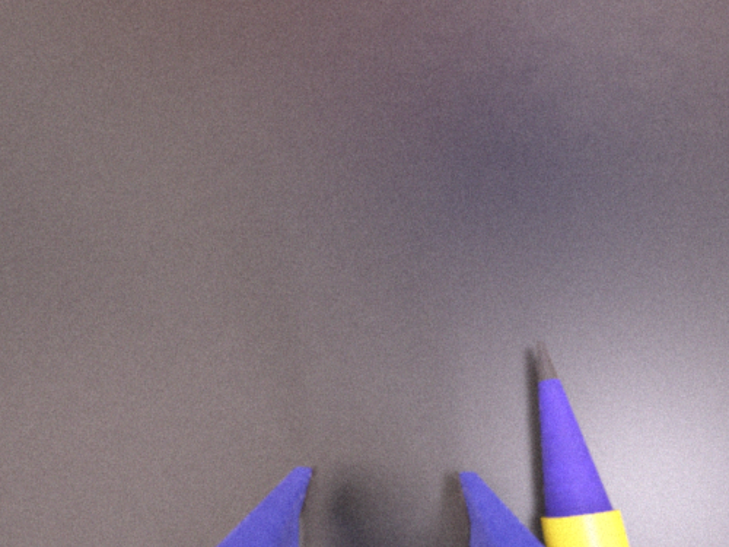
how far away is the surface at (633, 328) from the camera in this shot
approx. 14.9 cm
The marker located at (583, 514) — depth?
approx. 12.1 cm
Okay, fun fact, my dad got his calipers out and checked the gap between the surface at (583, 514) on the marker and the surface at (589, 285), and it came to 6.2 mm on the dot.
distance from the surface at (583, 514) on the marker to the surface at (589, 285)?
6.2 mm can't be right. It looks like about 6.2 cm.
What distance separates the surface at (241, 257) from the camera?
approx. 18.2 cm
